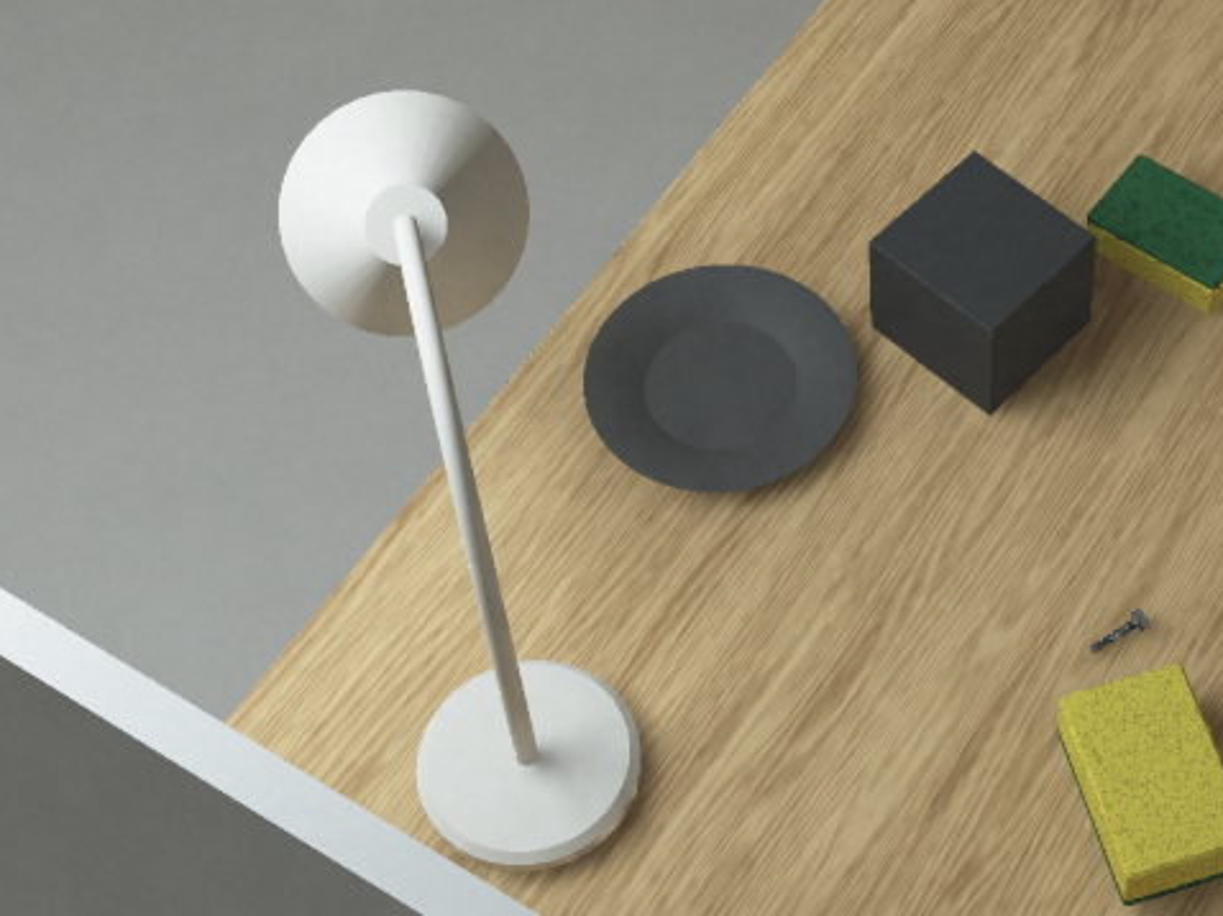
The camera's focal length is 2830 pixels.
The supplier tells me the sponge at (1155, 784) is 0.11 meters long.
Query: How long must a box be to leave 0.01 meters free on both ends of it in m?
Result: 0.13
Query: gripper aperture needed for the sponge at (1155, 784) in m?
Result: 0.07
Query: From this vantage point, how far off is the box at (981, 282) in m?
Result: 1.58
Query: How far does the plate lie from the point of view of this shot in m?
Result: 1.64
